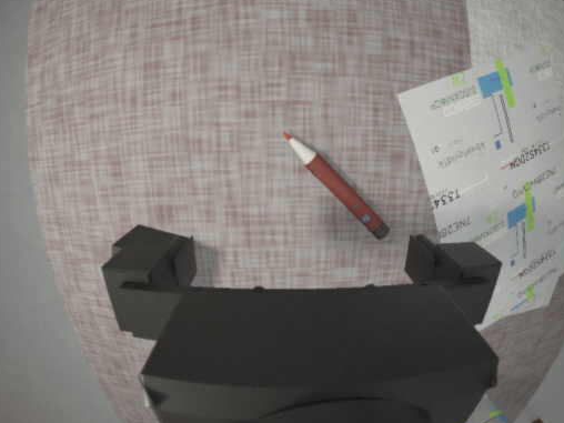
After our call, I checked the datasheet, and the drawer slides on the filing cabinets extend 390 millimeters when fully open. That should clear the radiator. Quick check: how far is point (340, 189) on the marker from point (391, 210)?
57 millimeters.
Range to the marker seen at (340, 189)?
227 millimeters.
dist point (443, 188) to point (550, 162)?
157 millimeters.
